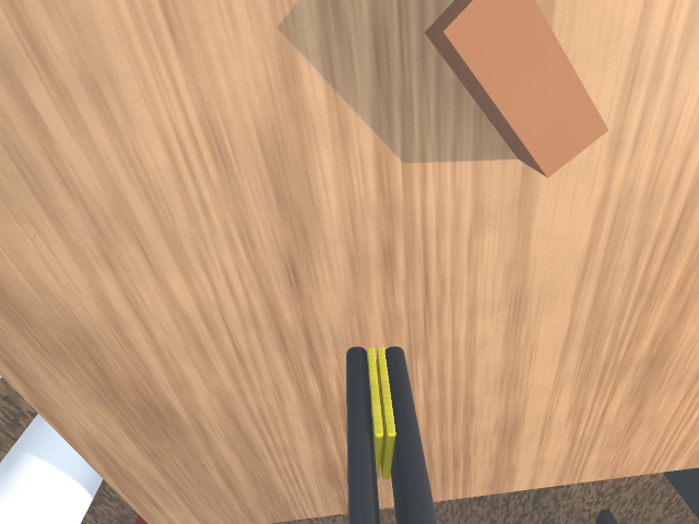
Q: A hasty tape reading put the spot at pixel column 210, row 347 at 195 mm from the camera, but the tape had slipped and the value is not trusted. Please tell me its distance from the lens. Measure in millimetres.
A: 224 mm.
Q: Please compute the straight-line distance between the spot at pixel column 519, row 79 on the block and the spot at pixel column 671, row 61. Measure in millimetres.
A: 82 mm.
